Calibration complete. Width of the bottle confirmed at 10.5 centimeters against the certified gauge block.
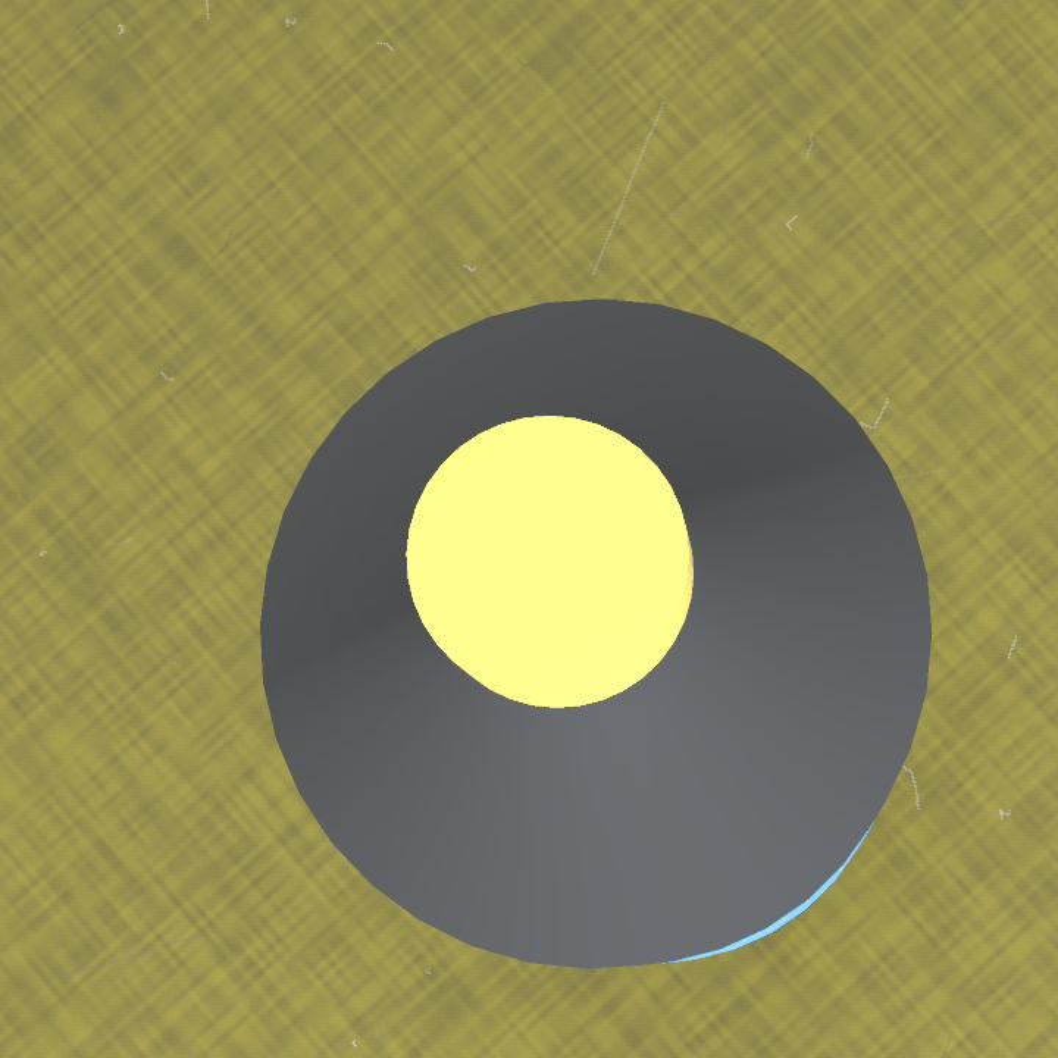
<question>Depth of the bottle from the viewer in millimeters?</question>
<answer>402</answer>
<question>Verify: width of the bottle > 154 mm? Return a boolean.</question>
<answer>False</answer>
